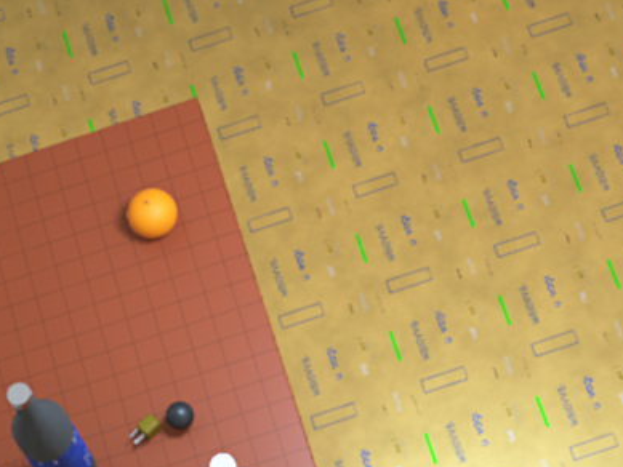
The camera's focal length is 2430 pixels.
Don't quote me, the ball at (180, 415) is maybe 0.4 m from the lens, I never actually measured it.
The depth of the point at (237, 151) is 4.3 m.
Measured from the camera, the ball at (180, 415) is 3.3 m away.
